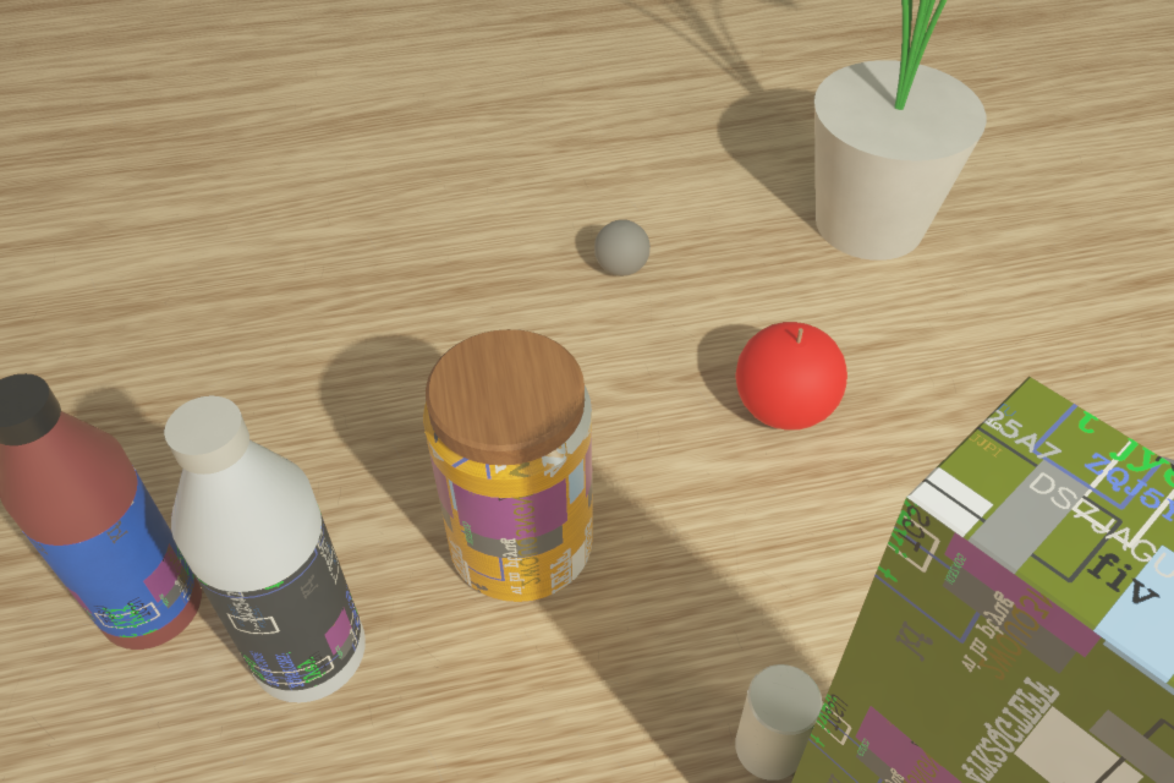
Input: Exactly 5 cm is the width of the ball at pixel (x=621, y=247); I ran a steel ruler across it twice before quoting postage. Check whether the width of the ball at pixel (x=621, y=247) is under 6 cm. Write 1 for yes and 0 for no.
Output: 1
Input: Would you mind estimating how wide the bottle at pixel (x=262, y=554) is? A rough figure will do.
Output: 8 cm
